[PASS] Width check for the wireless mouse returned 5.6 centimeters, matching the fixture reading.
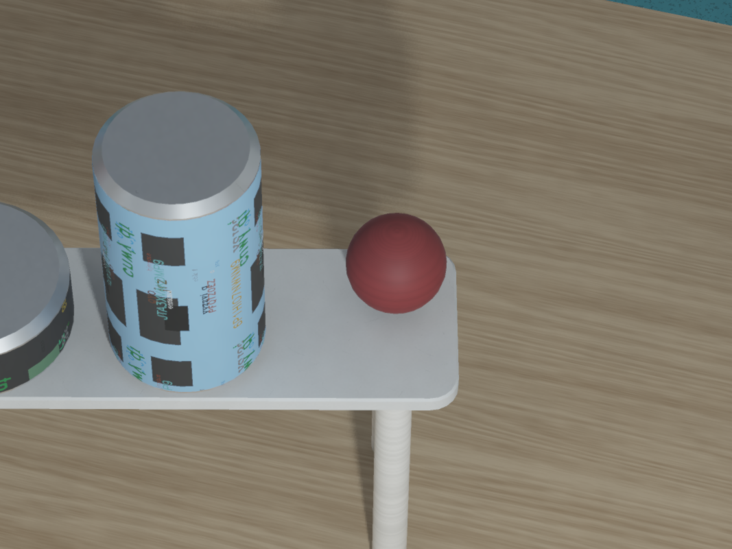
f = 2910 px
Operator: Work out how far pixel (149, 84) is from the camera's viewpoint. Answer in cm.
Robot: 150.5 centimeters
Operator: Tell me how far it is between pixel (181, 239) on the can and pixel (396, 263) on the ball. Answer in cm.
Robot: 11.6 centimeters
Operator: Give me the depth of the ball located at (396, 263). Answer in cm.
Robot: 120.8 centimeters
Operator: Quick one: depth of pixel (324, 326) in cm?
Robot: 123.6 centimeters
